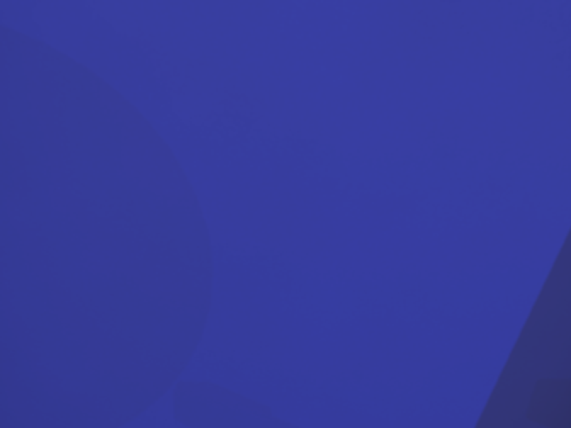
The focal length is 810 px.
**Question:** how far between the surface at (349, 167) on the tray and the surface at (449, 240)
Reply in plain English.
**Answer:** Close to 0.9 in.

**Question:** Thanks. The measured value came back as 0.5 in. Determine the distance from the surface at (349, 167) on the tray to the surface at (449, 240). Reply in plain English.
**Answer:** Straight line: 0.5 in.

